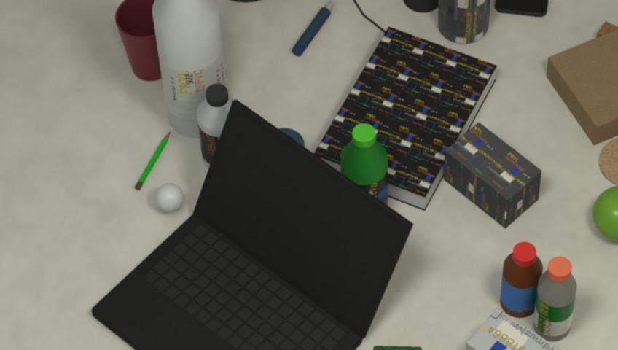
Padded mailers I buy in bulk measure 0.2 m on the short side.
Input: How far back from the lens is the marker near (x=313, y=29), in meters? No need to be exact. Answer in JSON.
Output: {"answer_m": 2.9}
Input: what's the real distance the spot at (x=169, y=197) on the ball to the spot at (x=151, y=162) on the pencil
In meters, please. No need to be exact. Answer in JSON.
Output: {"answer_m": 0.1}
